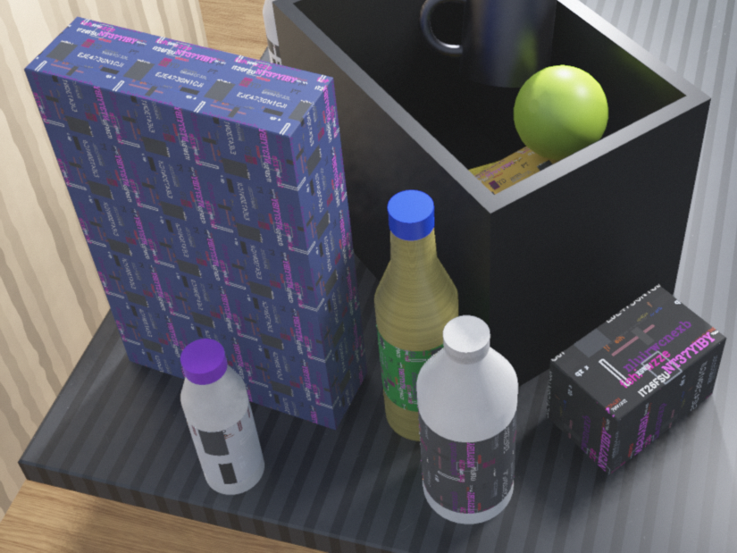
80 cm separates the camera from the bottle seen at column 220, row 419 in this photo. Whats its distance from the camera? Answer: 80 cm
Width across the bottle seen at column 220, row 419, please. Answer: 4.5 cm
